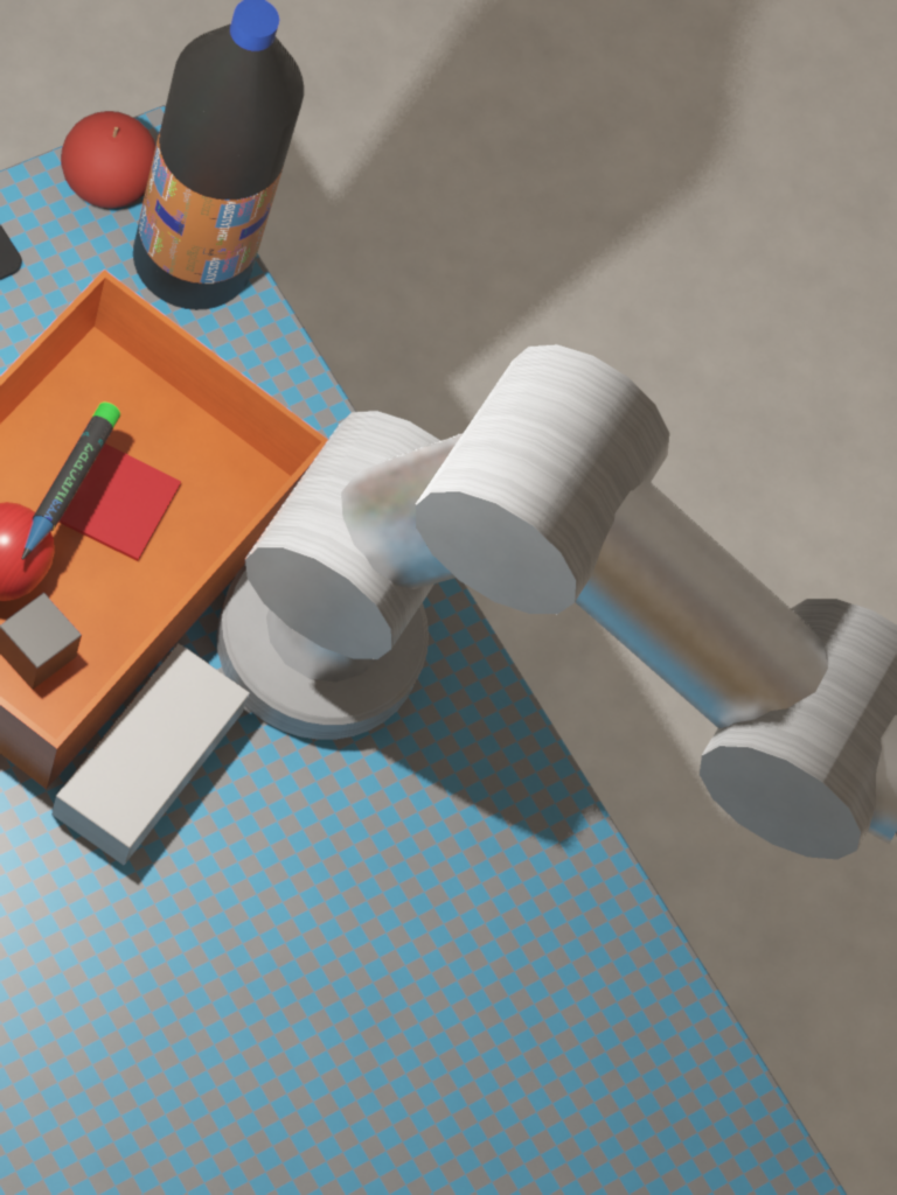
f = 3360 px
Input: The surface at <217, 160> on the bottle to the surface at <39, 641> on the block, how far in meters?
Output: 0.34
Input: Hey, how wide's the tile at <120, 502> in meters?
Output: 0.06
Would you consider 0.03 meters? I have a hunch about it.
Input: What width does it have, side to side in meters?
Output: 0.06
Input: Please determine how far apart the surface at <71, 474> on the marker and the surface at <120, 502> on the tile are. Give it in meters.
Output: 0.08
